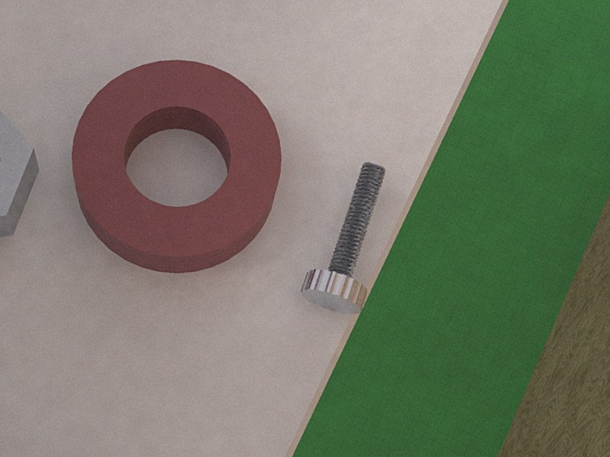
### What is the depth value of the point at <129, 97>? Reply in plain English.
Somewhere near 16.5 inches.

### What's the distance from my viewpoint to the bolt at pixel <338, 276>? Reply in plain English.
Estimated at 16.1 inches.

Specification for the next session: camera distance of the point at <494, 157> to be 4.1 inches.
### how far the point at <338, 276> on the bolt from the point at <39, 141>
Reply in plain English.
I get 4.1 inches.

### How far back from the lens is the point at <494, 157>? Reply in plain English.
It's roughly 44.9 inches from the lens.

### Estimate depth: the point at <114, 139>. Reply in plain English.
Roughly 16.3 inches from the viewpoint.

